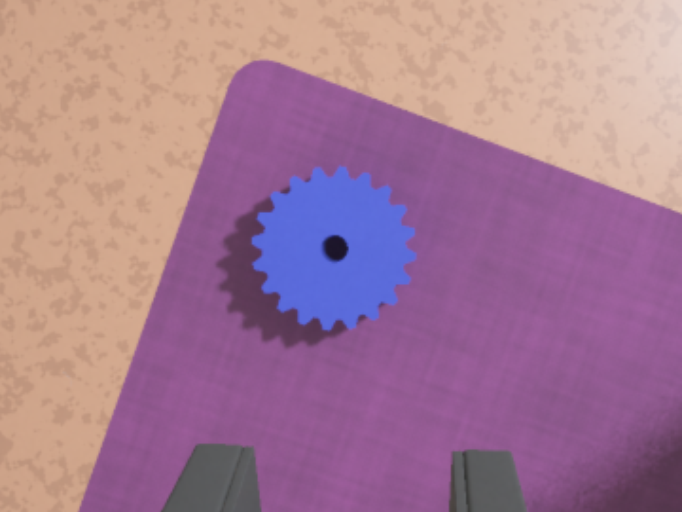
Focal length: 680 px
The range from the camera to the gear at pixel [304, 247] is 22.6 centimeters.
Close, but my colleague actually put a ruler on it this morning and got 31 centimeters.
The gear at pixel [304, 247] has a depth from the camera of 31 centimeters.
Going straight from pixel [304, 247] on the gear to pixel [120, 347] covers 10.7 centimeters.
